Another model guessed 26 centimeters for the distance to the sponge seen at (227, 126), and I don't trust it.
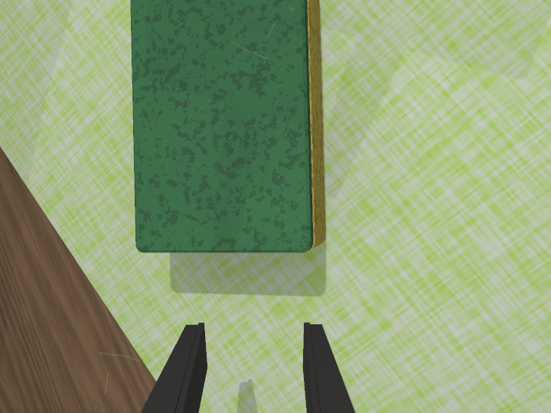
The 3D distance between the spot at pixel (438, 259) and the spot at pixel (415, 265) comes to 0.8 centimeters.
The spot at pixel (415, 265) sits 16.2 centimeters from the camera.
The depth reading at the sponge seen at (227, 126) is 14.6 centimeters.
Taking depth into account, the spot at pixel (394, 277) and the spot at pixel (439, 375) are 3.8 centimeters apart.
